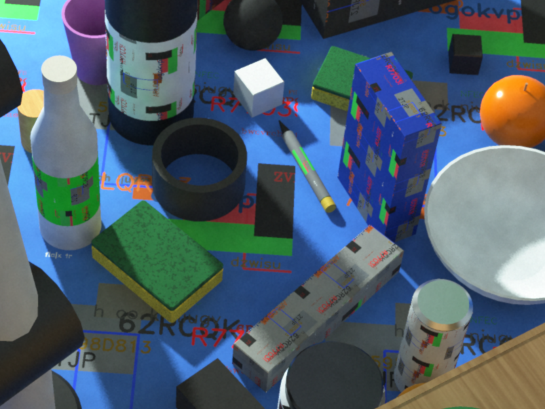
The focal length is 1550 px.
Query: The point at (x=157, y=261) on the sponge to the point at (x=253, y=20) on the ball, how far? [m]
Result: 0.3 metres
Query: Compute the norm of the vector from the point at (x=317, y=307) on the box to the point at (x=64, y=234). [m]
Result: 0.25 metres
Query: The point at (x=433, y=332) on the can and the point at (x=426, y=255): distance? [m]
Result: 0.21 metres
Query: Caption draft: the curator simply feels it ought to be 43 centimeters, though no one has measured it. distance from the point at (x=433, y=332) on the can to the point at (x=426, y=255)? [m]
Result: 0.21 metres
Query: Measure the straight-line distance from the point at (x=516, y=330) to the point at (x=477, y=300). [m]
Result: 0.05 metres
